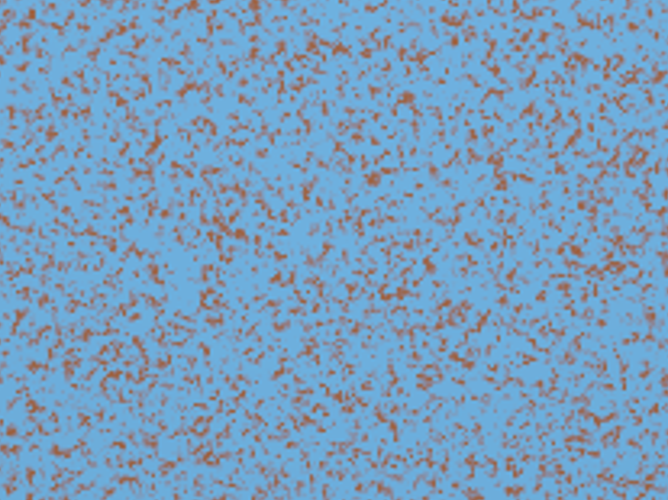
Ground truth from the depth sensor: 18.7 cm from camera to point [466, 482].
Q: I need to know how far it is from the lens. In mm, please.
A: 187
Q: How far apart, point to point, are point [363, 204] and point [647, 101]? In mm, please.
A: 46
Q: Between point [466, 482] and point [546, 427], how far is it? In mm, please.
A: 16
